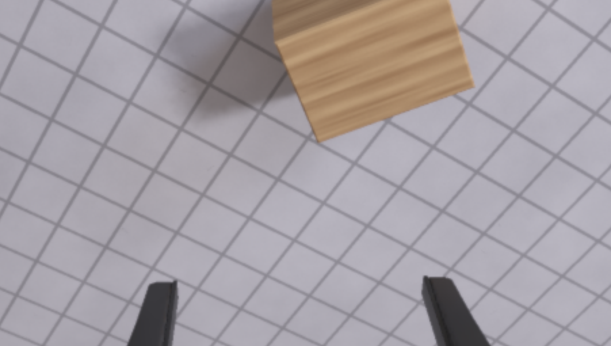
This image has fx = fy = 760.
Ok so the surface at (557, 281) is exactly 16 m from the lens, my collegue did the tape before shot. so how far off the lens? That 16 m doesn't fit this picture. I'd estimate 16 inches.
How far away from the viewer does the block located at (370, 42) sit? roughly 11 inches
